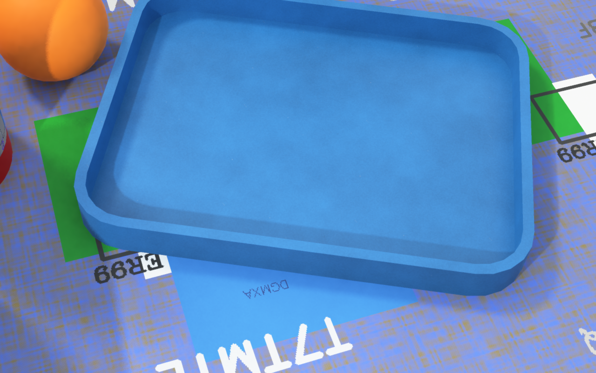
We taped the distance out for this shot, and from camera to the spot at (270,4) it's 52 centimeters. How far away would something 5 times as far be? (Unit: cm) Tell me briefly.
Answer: That would be 260 cm.
